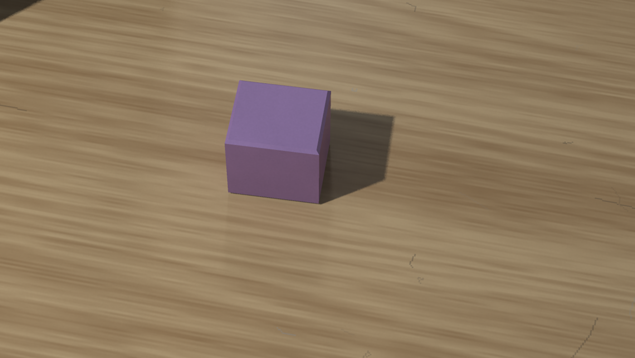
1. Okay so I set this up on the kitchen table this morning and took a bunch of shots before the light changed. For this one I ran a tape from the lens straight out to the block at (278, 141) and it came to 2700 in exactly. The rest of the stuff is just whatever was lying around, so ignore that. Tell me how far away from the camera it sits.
I think there's been a mix-up: it looks like 22.3 in, not 2700 in.
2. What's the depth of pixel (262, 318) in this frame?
22.1 in
